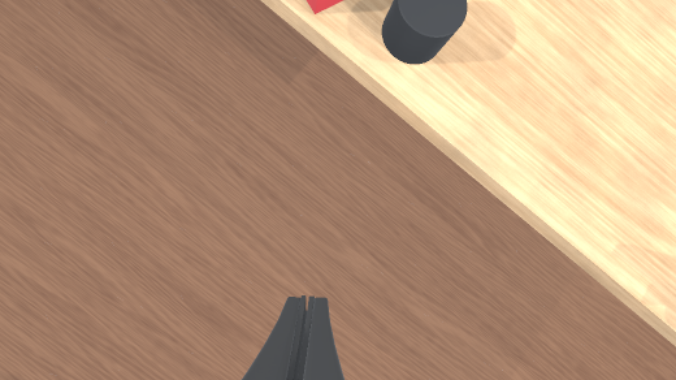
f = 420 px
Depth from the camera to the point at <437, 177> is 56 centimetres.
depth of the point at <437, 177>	56 centimetres
